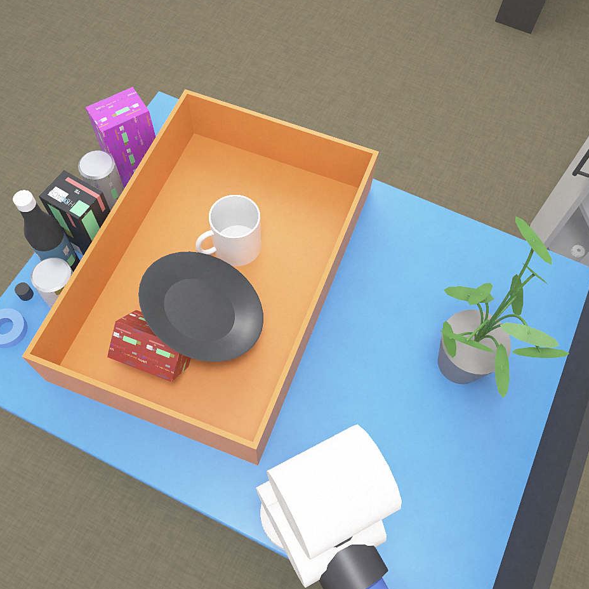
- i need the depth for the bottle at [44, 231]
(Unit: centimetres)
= 107.8
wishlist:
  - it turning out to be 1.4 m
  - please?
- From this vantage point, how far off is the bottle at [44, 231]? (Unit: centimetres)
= 107.8
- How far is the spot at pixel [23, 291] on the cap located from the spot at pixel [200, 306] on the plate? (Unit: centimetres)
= 33.3
